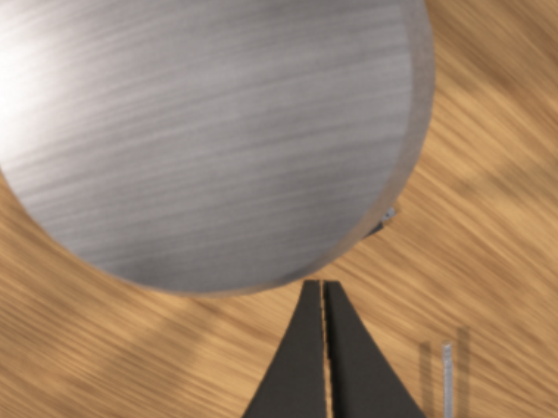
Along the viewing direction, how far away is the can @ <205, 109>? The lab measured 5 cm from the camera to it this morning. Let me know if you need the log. 5 cm
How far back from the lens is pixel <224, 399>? 22 cm
